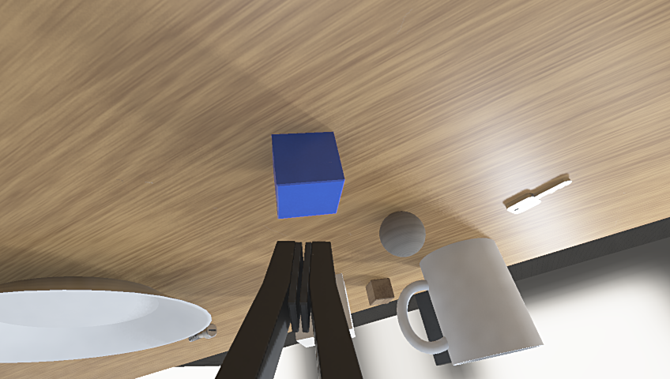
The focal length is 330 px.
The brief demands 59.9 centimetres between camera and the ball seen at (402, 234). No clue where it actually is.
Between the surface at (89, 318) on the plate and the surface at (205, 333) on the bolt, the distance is 12.4 centimetres.
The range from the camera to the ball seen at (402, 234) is 20.8 centimetres.
